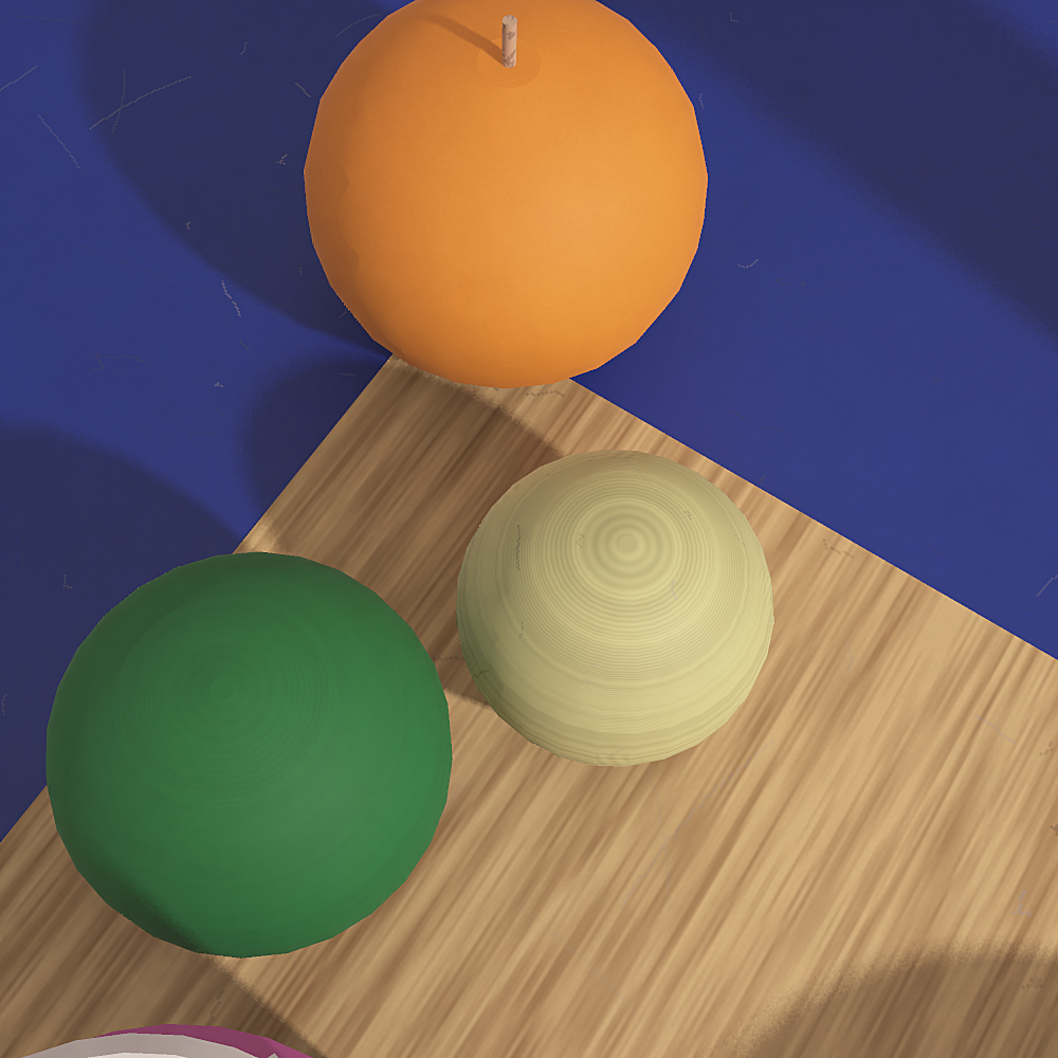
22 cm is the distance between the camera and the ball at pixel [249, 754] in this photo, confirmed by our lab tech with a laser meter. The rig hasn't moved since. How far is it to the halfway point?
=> That would be 11 cm.
